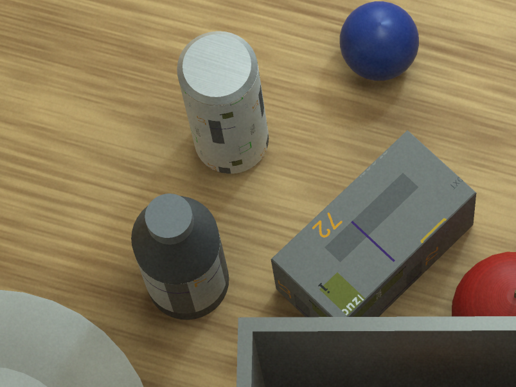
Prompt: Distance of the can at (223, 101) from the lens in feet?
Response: The distance between the lens and the can at (223, 101) is 4.5 feet.

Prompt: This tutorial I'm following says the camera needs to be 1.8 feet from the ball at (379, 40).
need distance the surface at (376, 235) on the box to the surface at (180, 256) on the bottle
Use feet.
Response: A string stretched from the surface at (376, 235) on the box to the surface at (180, 256) on the bottle would measure 0.4 feet.

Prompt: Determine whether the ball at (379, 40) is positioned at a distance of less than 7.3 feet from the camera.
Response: Yes

